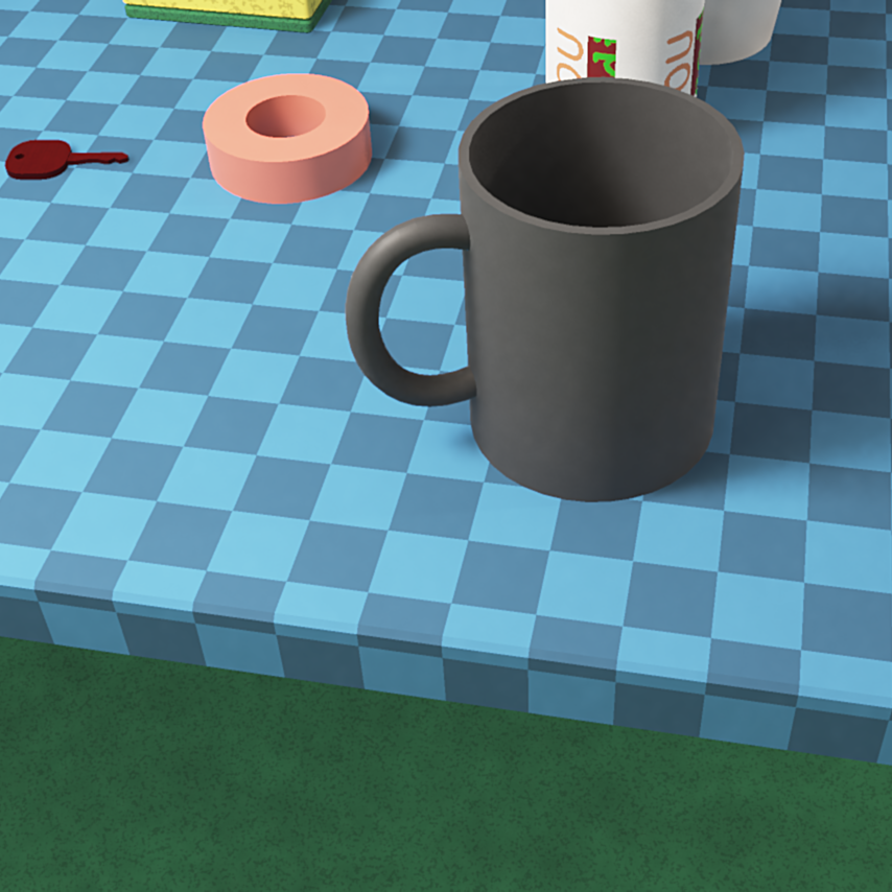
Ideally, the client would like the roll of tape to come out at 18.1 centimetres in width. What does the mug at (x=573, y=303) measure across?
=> The width of the mug at (x=573, y=303) is 10.5 centimetres.
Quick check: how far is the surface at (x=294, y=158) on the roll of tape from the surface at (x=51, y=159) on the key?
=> The straight-line distance between the surface at (x=294, y=158) on the roll of tape and the surface at (x=51, y=159) on the key is 10.8 centimetres.
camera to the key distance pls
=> Relative to the camera, the key sits at a depth of 58.4 centimetres.
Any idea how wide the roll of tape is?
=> The width of the roll of tape is 6.3 centimetres.
